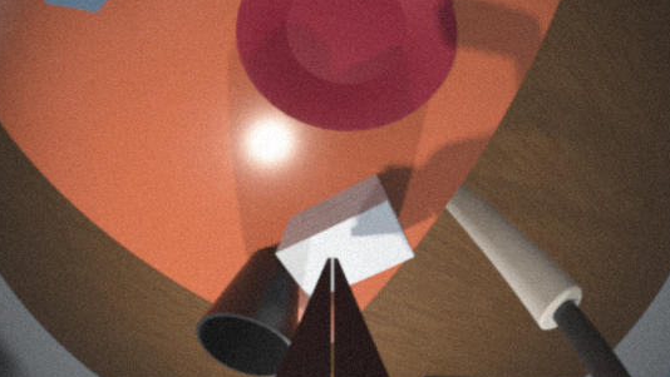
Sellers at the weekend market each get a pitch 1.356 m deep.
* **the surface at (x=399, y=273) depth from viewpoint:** 1.144 m
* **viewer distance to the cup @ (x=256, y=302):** 0.176 m
